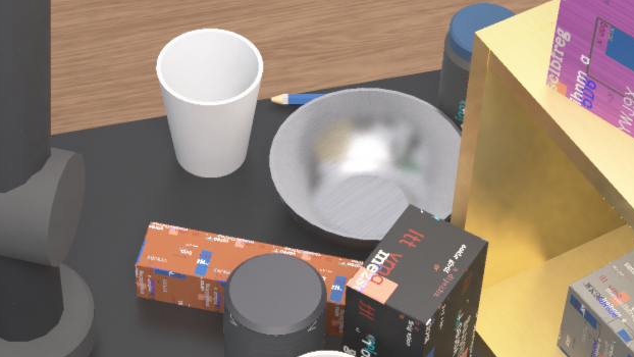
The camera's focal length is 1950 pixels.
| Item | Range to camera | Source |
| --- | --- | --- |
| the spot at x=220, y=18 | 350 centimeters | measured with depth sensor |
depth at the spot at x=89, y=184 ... 183 centimeters
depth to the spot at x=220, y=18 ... 350 centimeters
